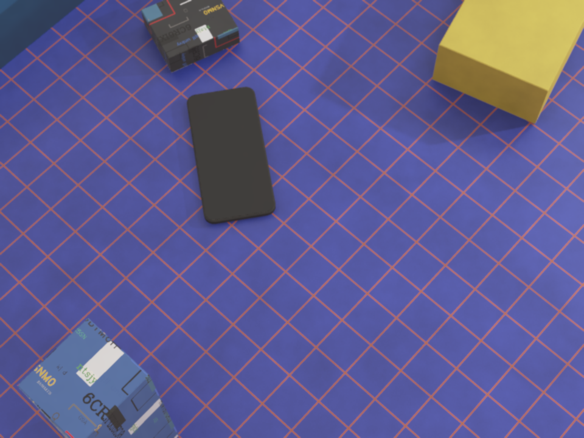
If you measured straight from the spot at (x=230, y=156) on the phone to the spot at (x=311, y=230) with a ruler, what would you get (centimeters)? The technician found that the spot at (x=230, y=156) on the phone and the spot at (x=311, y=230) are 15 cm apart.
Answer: 15 centimeters.
